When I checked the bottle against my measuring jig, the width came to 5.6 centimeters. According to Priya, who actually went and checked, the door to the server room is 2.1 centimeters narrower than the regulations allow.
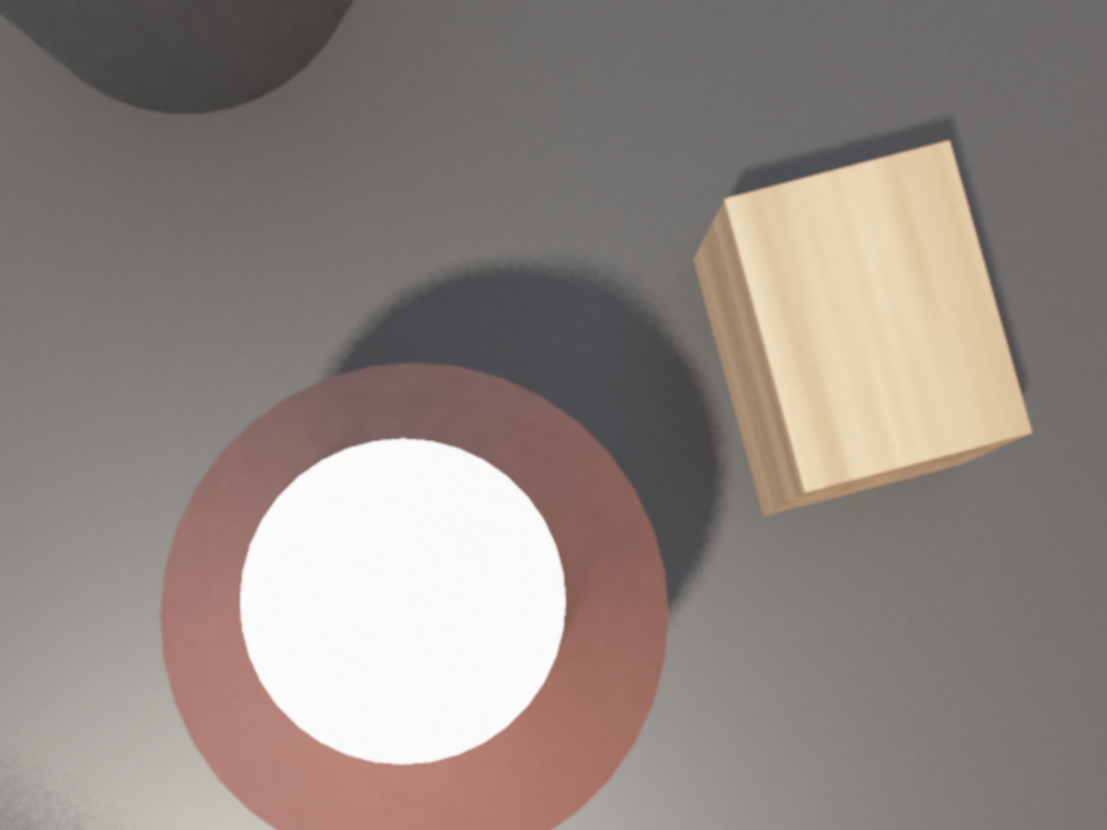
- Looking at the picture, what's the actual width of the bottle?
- 5.6 centimeters.
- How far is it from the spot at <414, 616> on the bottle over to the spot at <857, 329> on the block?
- About 11.7 centimeters.
